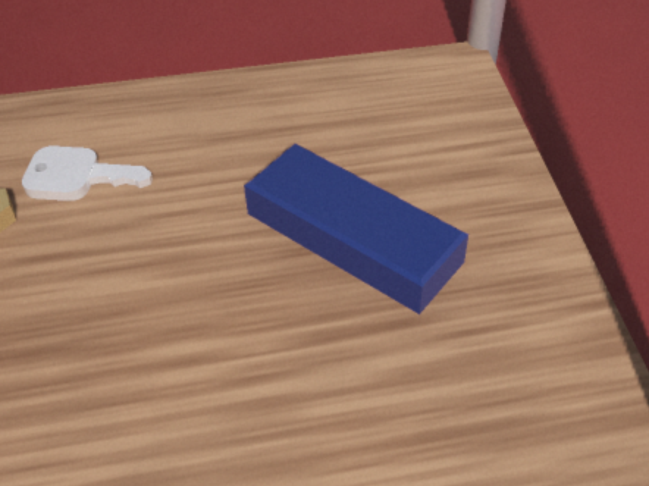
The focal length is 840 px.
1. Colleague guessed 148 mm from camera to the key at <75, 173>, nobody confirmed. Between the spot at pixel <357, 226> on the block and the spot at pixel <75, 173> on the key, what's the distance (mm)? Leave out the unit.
92
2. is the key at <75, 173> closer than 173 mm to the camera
nope
